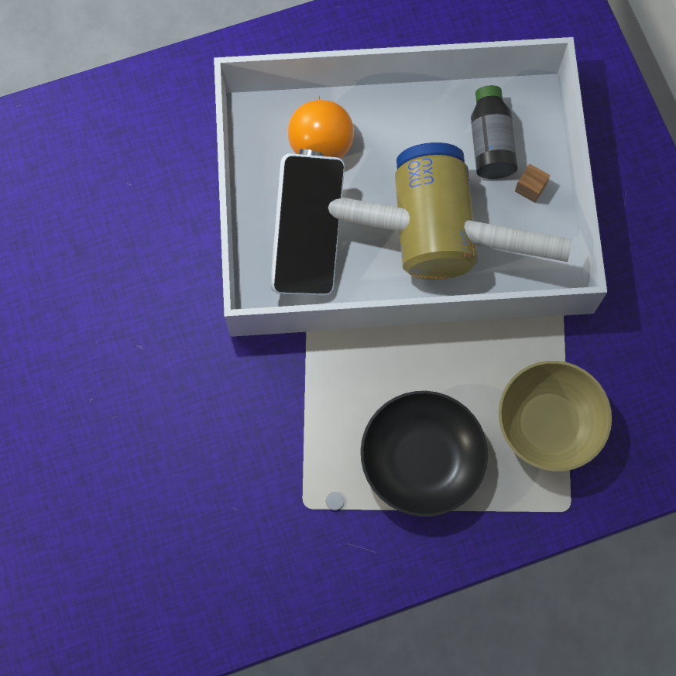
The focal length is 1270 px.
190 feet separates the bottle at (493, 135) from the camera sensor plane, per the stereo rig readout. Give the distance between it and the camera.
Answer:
190 feet can't be right. It looks like about 4.6 feet.
